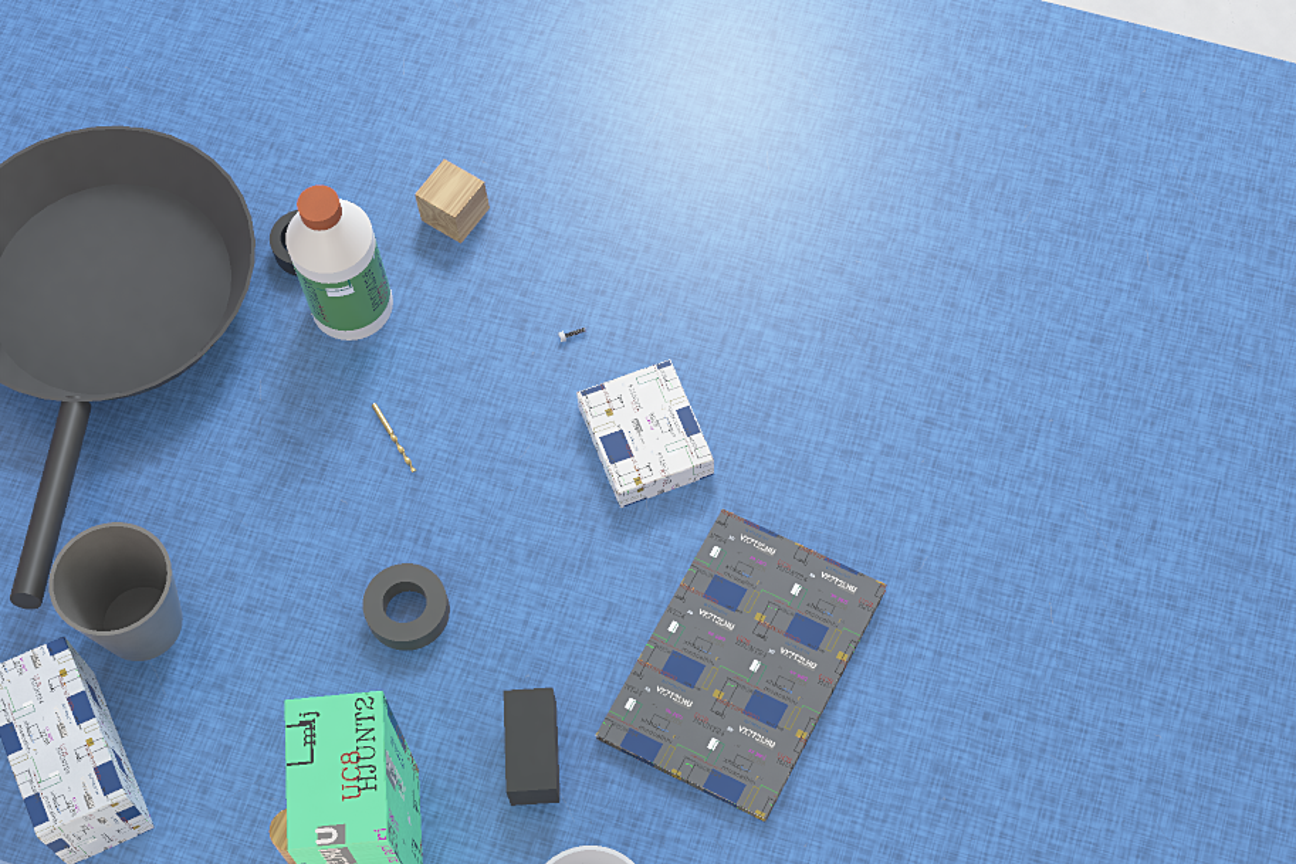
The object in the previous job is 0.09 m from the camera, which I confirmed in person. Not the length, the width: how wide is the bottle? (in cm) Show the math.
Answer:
Distance from the camera ≈ 159.3 cm
Edges: (298, 276), (377, 247)
Apparent size = √((377 − 298)² + (276 − 247)²) = 84 px
Focal length ≈ 2190 px
True size = distance from the camera × apparent size / focal length = 159.3 × 84 / 2190 = 6.1 cm
